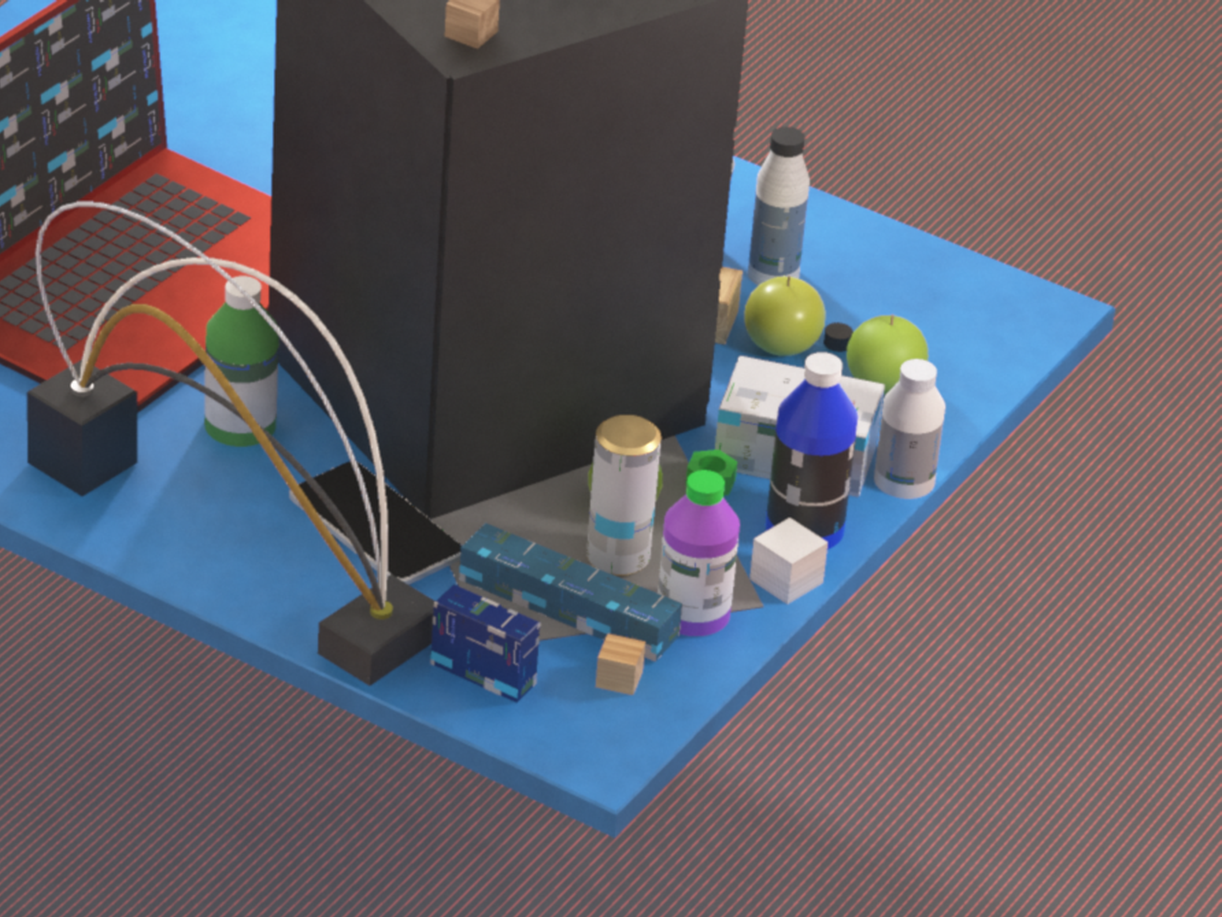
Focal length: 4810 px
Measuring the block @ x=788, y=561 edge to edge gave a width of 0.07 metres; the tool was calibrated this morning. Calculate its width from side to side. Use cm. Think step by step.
Actual span ≈ 7.0 cm (your figure)
No estimate is needed, so the answer is 7.0 cm.
